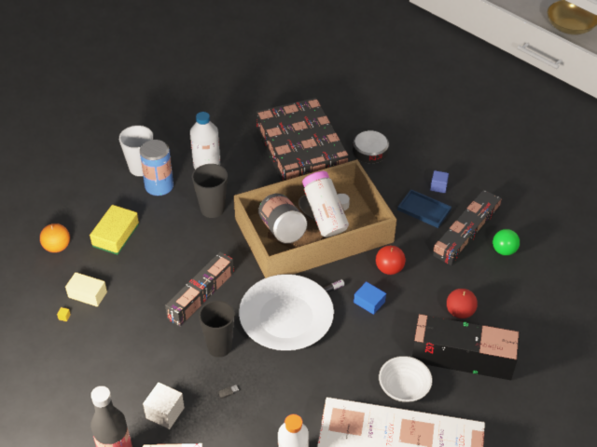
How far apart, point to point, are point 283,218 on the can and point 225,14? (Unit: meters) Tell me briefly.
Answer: About 0.91 m apart.
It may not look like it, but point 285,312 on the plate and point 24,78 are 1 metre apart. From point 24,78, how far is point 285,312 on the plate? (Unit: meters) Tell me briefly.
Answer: Straight line: 1 m.
